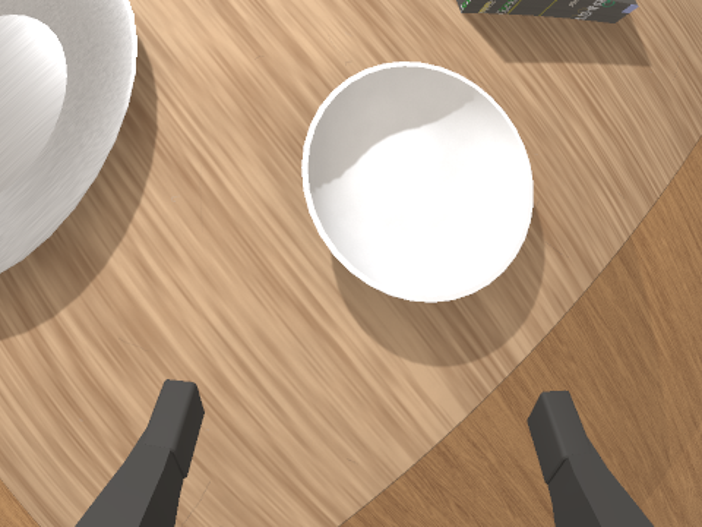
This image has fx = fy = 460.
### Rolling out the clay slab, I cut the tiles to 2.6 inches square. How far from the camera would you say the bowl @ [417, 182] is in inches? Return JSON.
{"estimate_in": 10.1}

